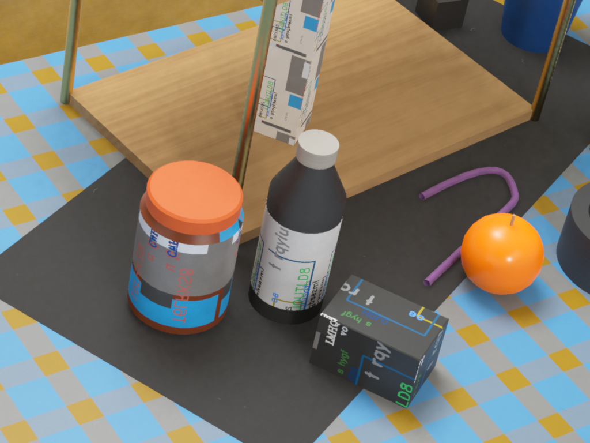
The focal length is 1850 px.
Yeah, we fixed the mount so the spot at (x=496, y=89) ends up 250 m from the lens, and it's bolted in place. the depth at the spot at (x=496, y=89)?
Roughly 1.68 m. The 250 m figure must have the wrong number or unit.
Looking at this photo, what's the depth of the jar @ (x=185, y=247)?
around 1.32 m
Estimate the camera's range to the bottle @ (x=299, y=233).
around 1.36 m
